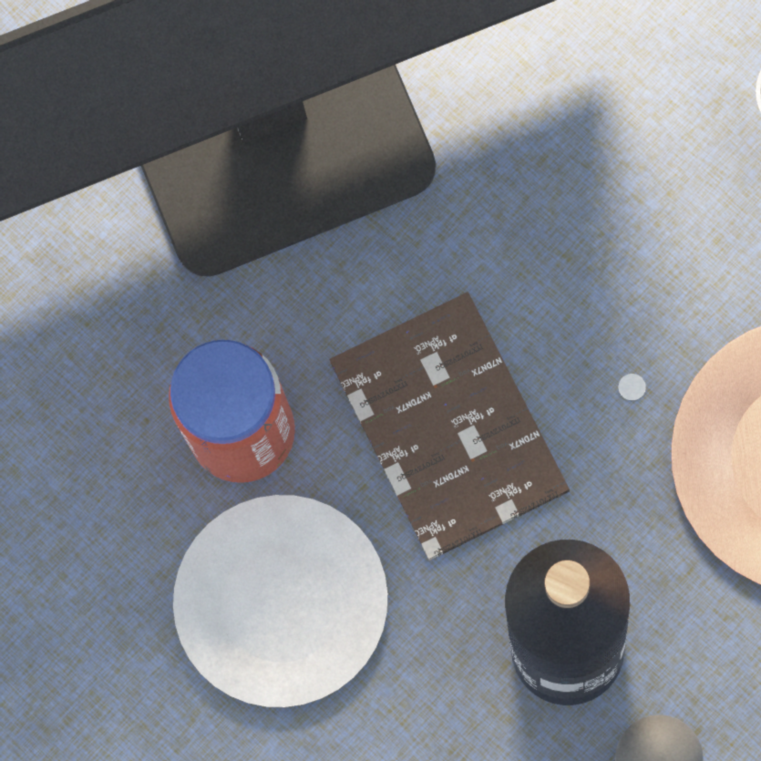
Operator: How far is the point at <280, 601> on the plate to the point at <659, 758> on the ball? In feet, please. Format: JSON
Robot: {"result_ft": 1.1}
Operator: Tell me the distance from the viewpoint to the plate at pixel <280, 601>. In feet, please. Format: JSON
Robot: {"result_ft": 7.9}
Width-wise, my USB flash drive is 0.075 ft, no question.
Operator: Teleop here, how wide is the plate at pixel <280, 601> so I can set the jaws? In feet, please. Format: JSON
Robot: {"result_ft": 0.5}
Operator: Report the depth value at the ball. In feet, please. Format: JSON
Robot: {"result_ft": 7.6}
